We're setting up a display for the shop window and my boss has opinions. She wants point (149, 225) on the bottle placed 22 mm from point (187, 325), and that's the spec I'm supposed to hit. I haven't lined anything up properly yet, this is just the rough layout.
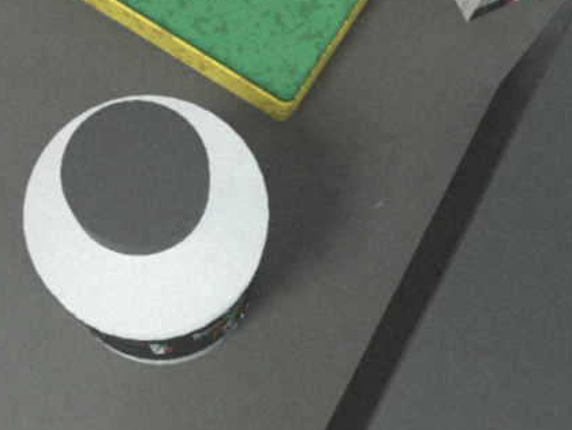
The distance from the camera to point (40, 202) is 251 mm.
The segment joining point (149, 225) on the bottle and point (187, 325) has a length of 42 mm.
